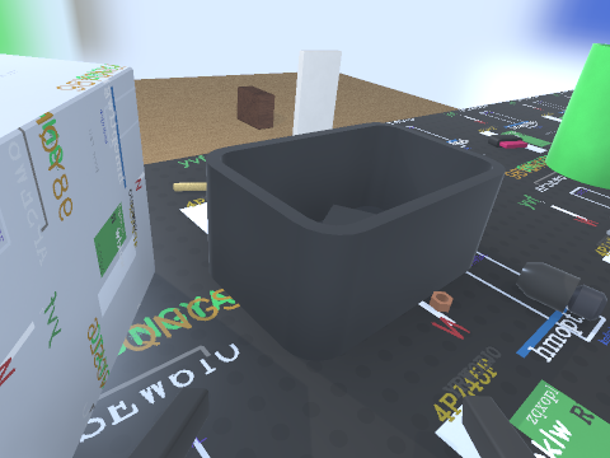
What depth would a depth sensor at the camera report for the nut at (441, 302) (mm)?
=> ~198 millimeters
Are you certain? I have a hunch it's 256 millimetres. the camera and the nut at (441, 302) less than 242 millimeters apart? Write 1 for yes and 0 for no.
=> 1
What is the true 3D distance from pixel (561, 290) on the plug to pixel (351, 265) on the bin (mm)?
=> ~123 millimeters
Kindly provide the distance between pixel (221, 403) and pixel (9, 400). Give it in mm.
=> ~69 millimeters
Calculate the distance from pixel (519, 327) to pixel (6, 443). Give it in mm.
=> ~197 millimeters
